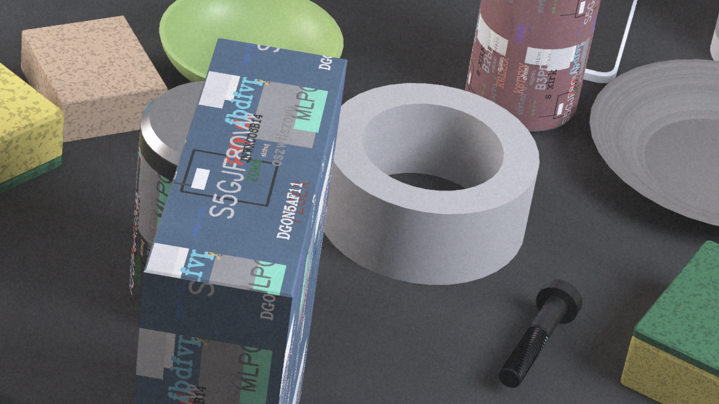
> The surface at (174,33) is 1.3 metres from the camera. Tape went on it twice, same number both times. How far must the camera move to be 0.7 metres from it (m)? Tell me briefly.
That comes to 0.6 metres.
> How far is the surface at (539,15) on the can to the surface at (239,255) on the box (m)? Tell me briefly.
0.423 metres
